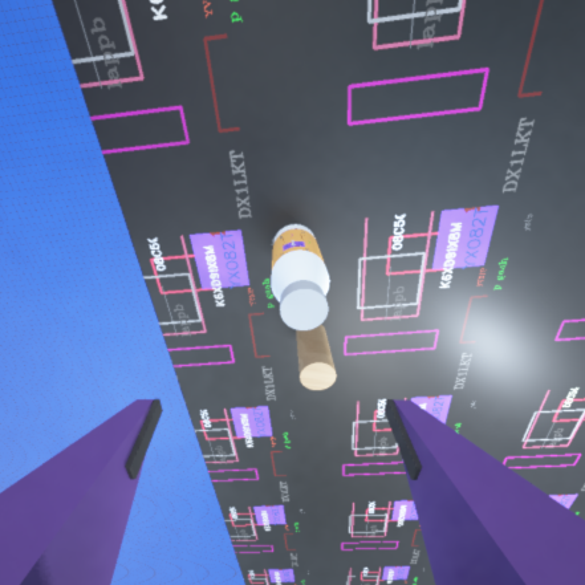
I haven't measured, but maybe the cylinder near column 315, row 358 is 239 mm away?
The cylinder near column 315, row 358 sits 286 mm from the camera.
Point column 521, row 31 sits 240 mm from the camera.
